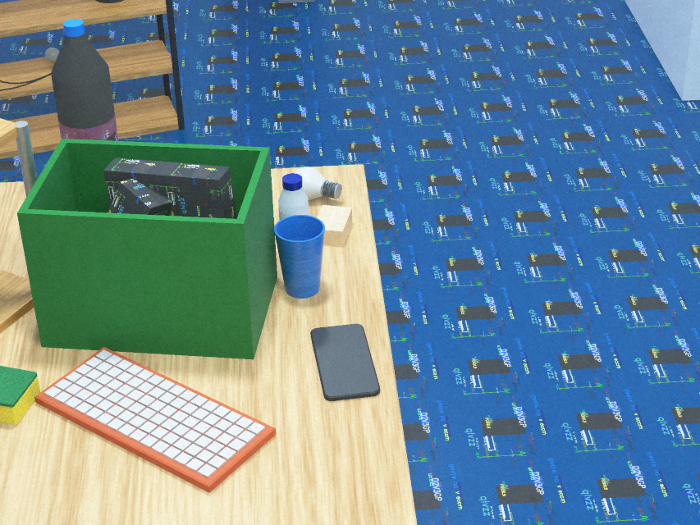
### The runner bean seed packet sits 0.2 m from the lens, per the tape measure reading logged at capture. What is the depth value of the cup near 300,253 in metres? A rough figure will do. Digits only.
2

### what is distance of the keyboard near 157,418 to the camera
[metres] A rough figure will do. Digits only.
1.8

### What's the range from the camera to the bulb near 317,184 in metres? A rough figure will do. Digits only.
2.2

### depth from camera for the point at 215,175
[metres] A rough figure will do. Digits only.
1.8

